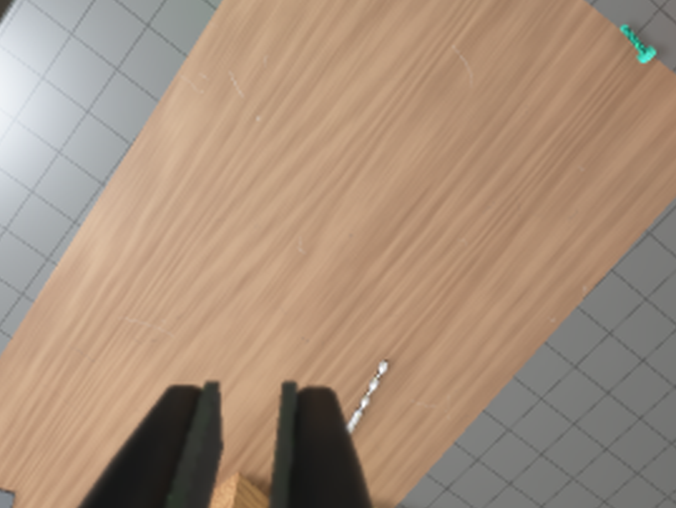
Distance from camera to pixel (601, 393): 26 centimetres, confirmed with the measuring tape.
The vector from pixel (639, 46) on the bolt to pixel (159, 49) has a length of 15.5 centimetres.
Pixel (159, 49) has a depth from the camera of 21.1 centimetres.
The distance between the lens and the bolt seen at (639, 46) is 21.3 centimetres.
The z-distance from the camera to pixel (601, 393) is 26 centimetres.
